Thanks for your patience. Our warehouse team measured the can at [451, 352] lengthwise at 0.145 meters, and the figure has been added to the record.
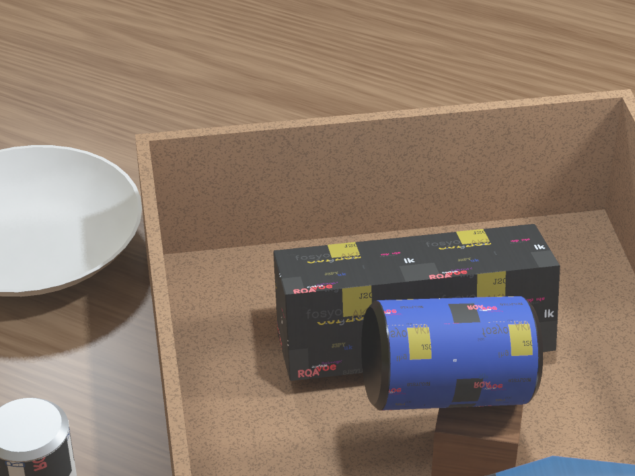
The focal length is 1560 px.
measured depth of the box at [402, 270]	1.345 meters
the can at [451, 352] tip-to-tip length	0.145 meters
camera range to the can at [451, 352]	1.199 meters
